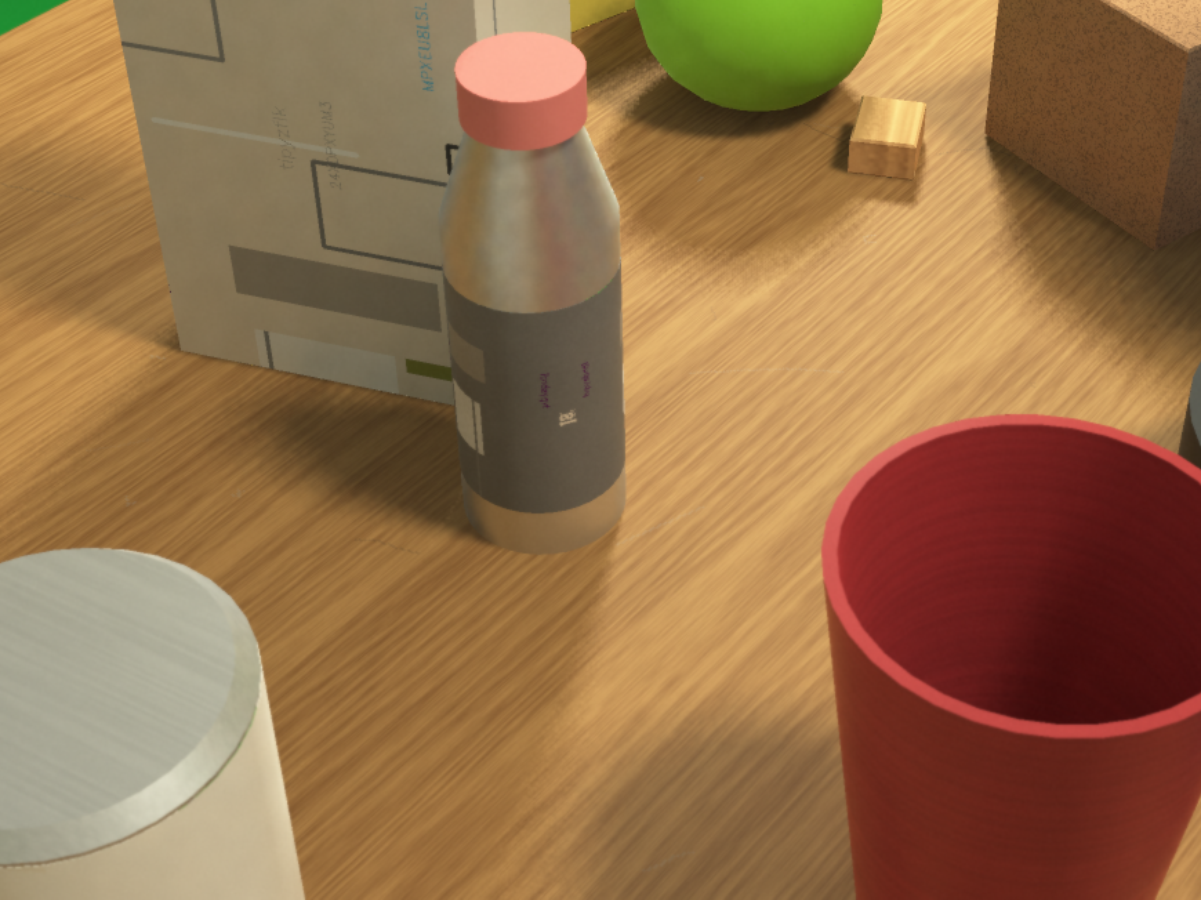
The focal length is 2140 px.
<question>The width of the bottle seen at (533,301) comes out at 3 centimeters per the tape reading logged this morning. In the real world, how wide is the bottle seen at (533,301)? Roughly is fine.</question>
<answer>3 centimeters, going by the figure you gave.</answer>
